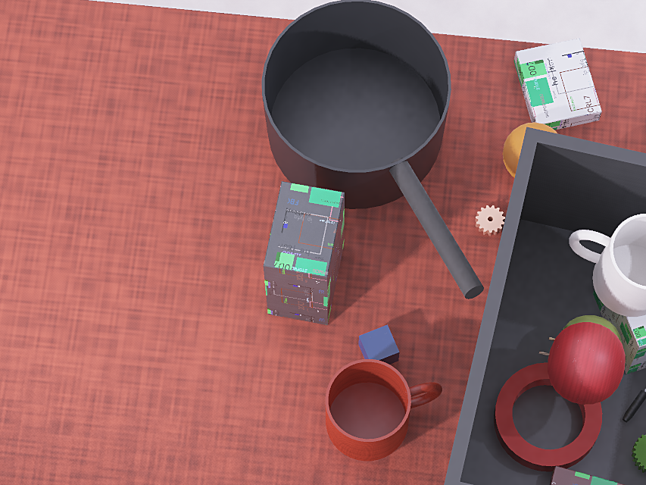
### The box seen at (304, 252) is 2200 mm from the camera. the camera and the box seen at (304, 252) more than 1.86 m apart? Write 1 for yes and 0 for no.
1

